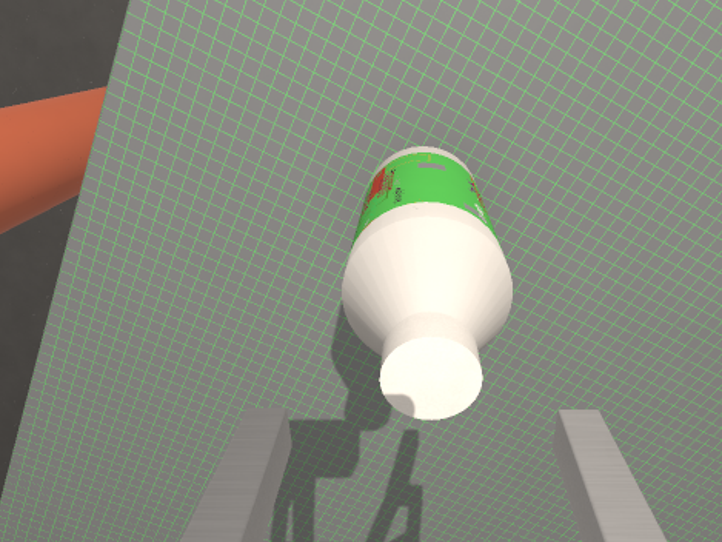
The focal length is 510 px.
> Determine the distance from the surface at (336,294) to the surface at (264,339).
6.1 cm
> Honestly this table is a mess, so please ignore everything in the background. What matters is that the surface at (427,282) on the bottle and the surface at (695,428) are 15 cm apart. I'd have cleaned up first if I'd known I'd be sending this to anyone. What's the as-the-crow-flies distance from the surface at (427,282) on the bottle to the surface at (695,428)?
15 cm
